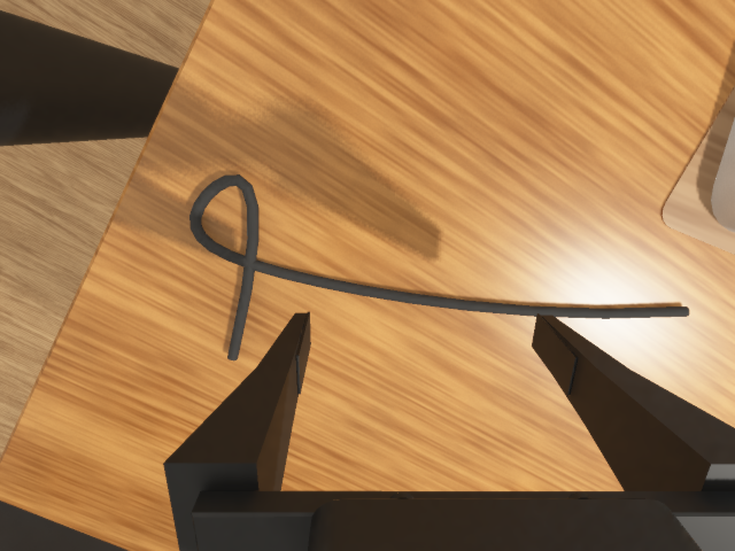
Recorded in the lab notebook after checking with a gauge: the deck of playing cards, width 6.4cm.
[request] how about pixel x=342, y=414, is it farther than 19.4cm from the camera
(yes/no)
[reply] Yes.
